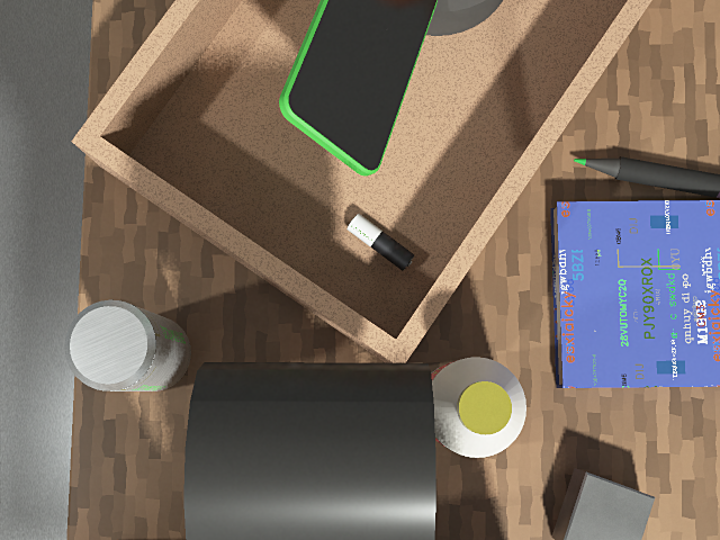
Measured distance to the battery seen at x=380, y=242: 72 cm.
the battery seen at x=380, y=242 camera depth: 72 cm.
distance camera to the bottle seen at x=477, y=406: 57.9 cm.
